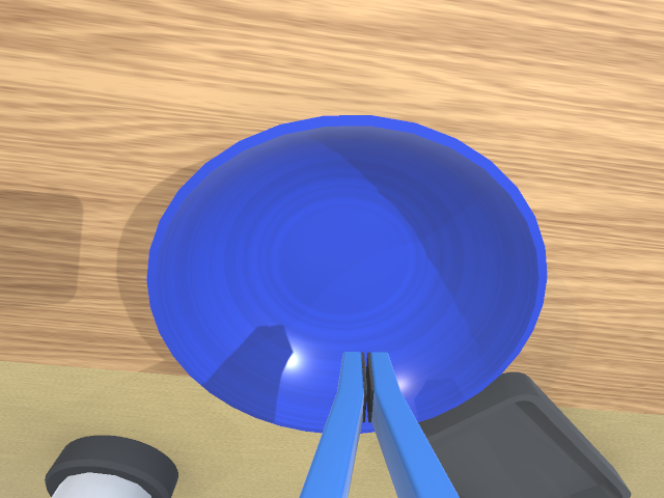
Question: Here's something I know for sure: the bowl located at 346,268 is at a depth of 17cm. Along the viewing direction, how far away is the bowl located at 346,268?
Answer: 17cm

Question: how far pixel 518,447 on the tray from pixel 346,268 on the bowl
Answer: 20.3cm

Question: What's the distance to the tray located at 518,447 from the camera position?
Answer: 24.8cm

